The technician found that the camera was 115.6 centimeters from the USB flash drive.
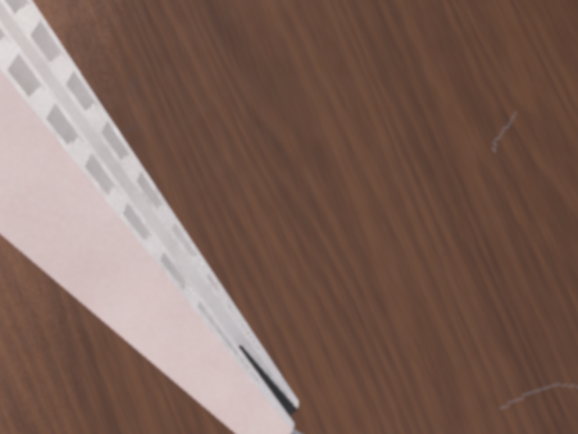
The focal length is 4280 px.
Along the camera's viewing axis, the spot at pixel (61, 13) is 97 centimeters out.
